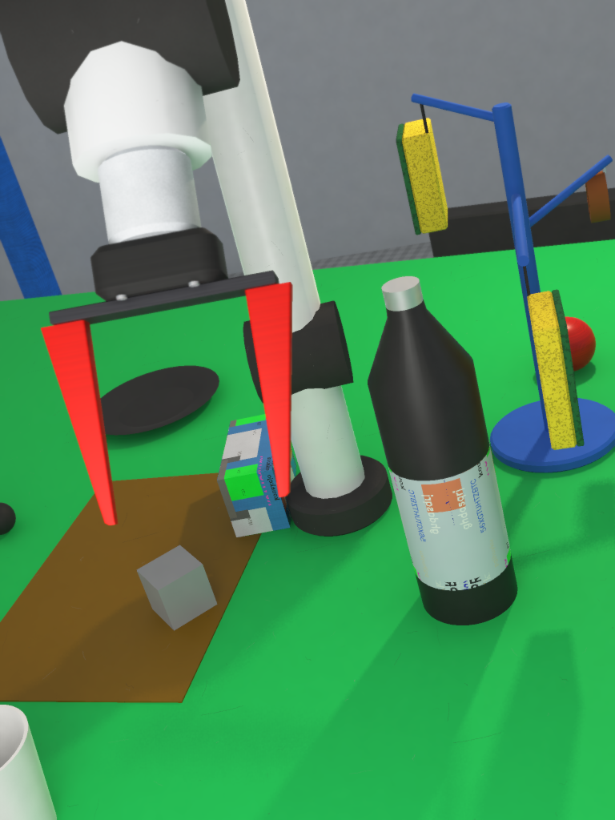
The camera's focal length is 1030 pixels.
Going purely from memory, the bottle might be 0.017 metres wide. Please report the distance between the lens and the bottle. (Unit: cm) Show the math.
Real span ≈ 8.5 cm
Endpoints: (388, 463), (488, 438)
Span in pixels = √((488 - 388)² + (463 - 438)²) = 103 px
Depth = focal length × real span / span in pixels = 1030 × 8.5 / 103 = 85.0 cm
